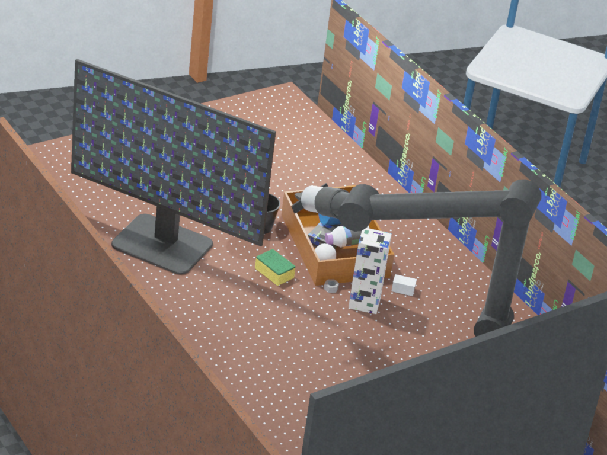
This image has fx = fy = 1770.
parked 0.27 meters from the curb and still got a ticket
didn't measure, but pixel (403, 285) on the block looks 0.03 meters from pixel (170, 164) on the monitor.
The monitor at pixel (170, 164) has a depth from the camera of 4.32 meters.
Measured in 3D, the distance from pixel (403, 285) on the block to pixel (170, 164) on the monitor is 0.65 meters.
